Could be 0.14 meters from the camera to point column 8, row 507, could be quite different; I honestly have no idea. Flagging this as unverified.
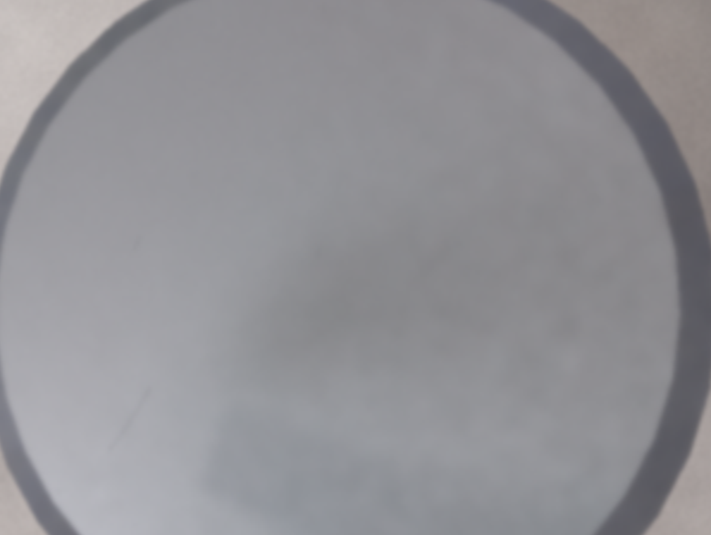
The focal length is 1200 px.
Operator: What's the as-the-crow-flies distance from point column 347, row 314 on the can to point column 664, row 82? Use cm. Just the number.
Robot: 12.8
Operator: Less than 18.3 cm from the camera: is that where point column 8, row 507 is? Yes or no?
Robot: No
